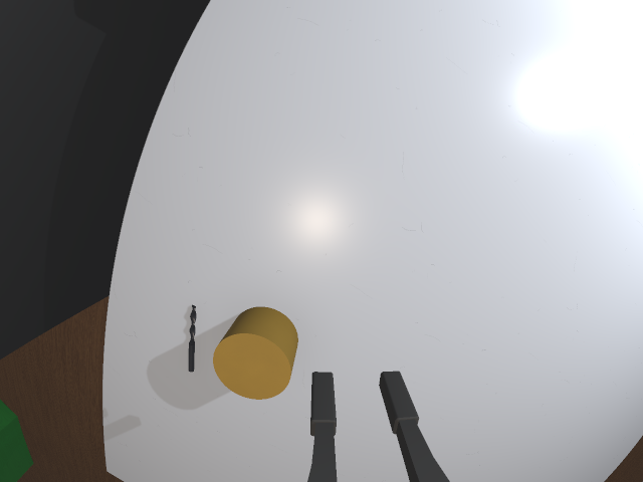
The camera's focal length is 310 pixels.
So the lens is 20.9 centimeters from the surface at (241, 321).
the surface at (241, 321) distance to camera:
20.9 centimeters
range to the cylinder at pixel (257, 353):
19.1 centimeters
